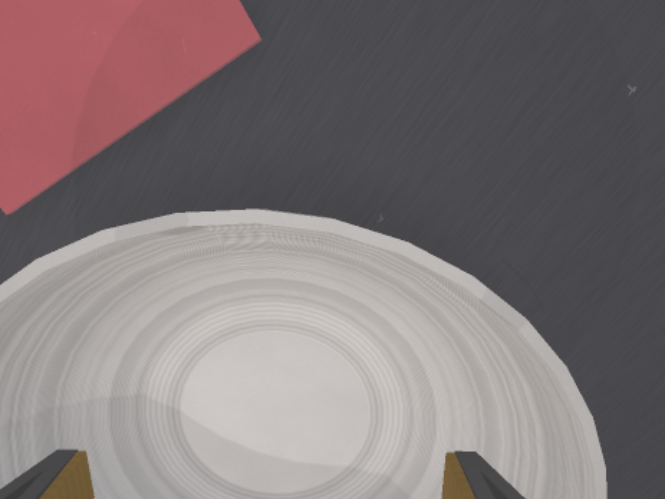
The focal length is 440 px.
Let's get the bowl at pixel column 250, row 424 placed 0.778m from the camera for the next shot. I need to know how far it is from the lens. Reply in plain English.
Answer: About 0.18m from the camera.
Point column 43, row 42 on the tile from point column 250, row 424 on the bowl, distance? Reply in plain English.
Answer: ~0.156m
